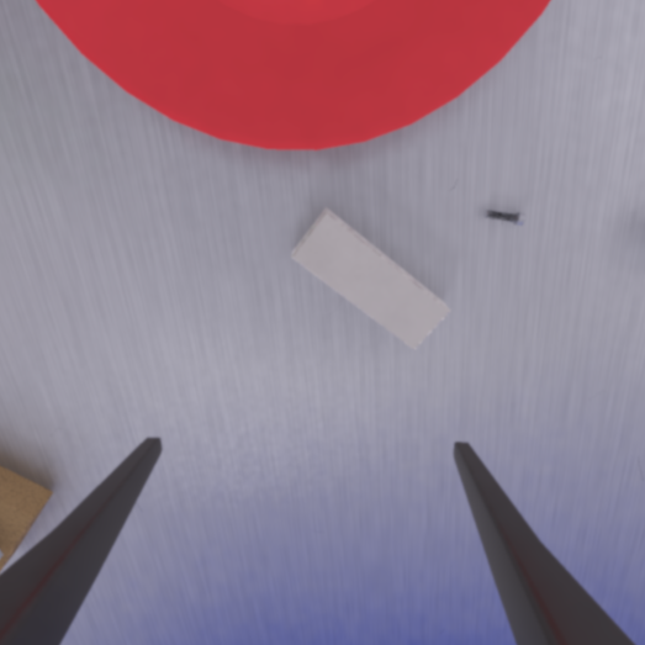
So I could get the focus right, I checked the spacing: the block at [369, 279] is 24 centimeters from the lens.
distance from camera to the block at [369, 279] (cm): 24
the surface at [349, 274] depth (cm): 23.9
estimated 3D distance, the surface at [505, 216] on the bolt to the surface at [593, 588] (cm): 31.7
